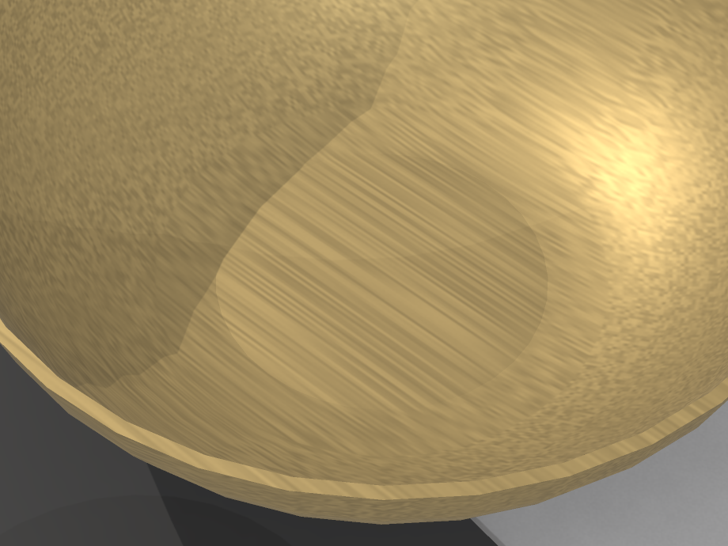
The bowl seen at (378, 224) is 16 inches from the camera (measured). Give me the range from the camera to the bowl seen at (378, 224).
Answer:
16 inches
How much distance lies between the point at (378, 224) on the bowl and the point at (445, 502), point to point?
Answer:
5 inches
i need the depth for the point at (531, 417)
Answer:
14 inches
